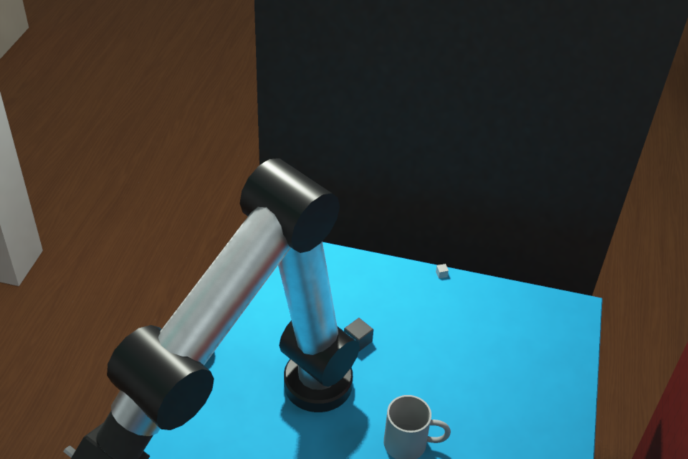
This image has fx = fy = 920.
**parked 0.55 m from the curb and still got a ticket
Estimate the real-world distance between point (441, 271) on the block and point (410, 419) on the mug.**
0.37 m

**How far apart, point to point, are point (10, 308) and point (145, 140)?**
0.9 m

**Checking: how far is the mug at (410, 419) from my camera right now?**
1.61 m

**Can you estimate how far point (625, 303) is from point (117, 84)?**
2.15 m

